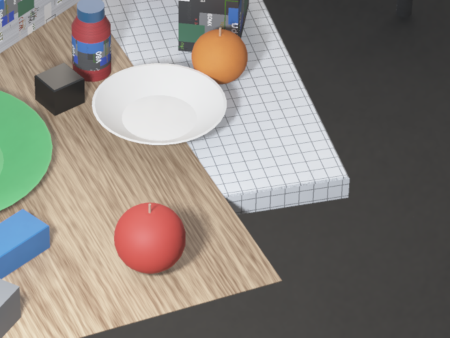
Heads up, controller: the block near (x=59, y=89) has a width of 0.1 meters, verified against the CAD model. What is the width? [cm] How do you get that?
Physical size: about 10.0 cm, as given
So the width is 10.0 cm.
